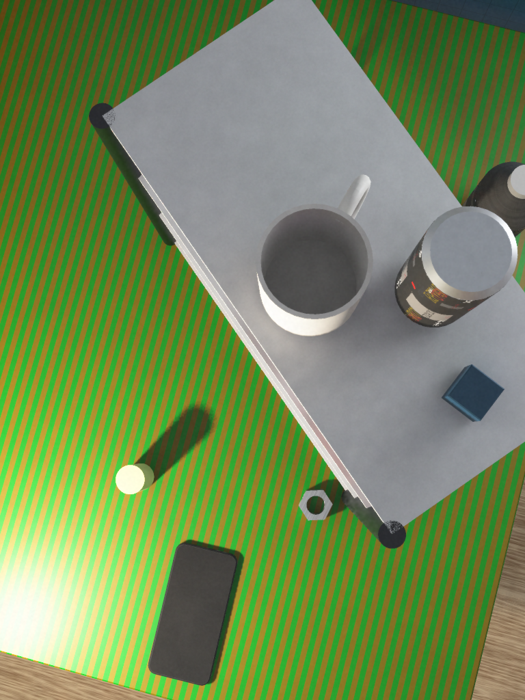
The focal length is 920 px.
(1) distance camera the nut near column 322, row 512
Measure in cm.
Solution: 100.8 centimetres
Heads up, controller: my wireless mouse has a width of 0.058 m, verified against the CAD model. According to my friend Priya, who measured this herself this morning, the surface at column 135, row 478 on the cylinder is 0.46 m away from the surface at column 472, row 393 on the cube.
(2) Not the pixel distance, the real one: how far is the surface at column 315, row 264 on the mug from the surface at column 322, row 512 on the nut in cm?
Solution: 43.8 centimetres
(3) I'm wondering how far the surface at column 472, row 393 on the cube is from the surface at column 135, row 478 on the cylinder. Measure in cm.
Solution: 46 centimetres
